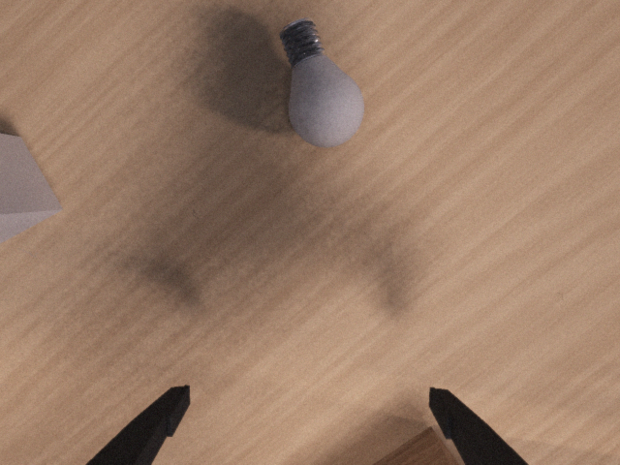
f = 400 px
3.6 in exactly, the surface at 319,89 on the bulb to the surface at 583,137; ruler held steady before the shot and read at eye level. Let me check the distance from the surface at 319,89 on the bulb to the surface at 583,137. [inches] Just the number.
3.6
